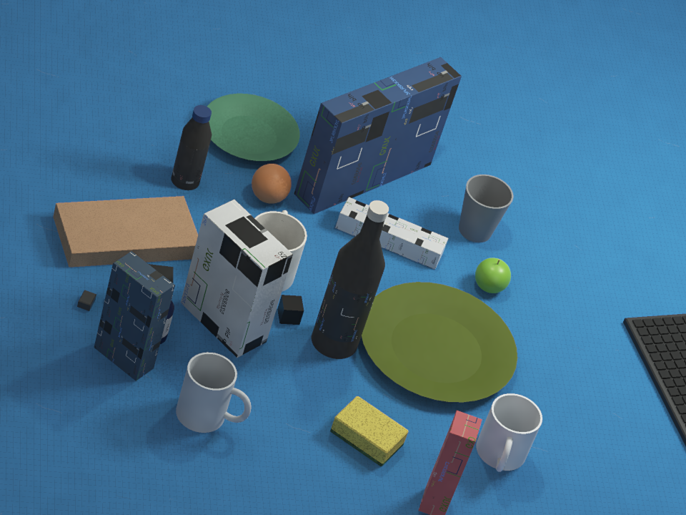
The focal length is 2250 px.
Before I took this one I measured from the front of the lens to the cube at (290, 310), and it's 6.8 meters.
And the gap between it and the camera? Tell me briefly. I'll go with the given 6.8 meters.
